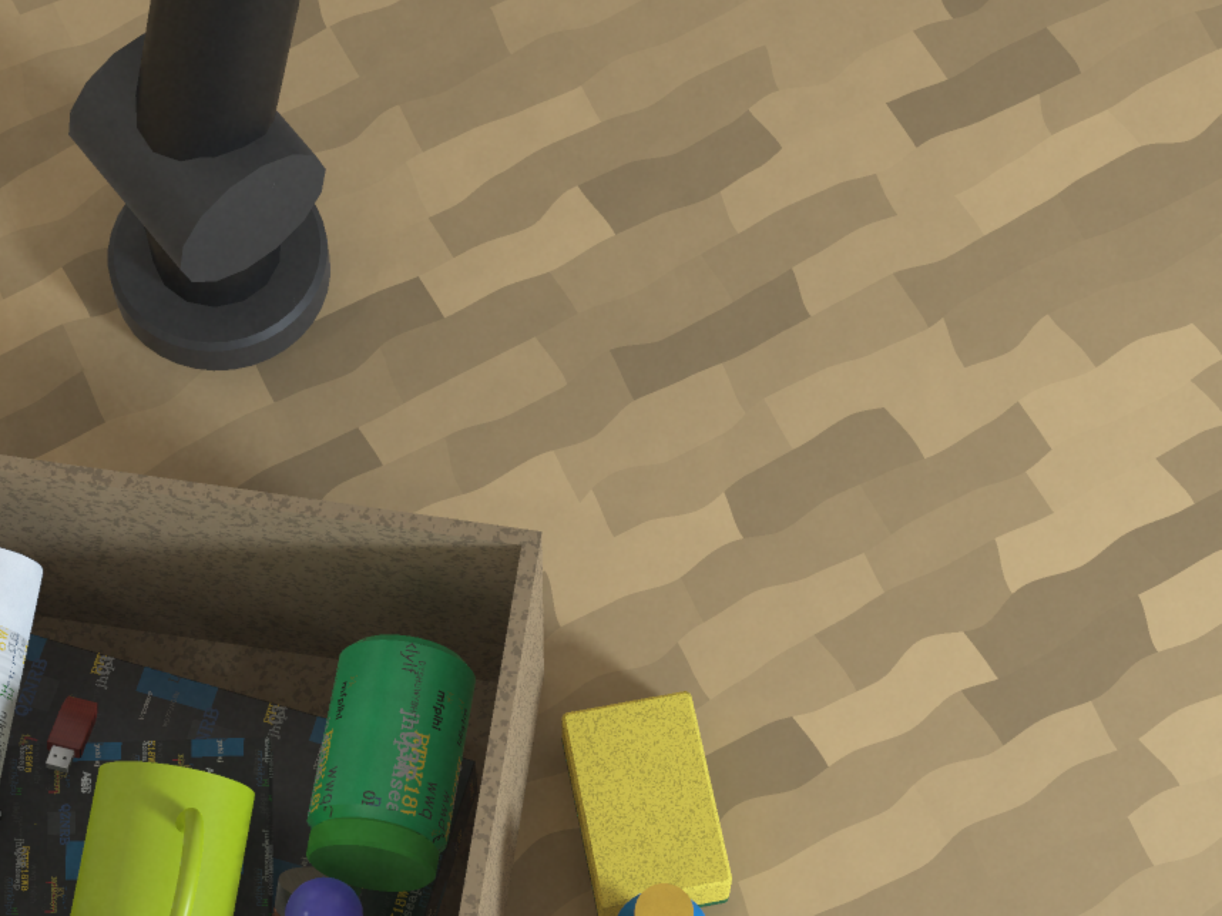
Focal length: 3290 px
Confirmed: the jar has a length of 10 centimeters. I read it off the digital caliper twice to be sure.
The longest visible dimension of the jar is 10 centimeters.
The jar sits 127 centimeters from the camera.
